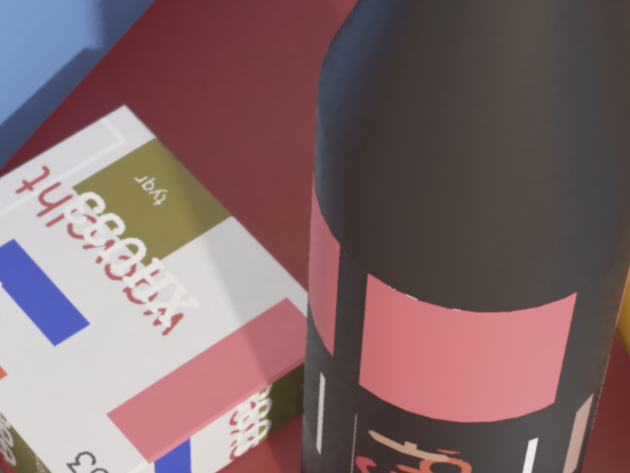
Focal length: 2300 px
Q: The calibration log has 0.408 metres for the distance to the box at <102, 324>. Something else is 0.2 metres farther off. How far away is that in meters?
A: That comes to 0.608 metres.
